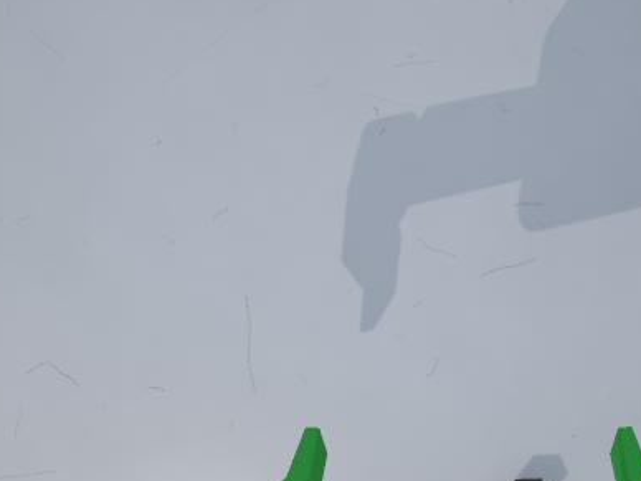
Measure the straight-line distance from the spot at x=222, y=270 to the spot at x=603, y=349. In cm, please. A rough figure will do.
12 cm.
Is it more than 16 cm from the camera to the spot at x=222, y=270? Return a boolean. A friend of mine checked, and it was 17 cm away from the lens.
True
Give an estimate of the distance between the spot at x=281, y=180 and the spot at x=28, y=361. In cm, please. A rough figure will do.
11 cm.
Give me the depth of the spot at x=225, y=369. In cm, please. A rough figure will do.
17 cm.
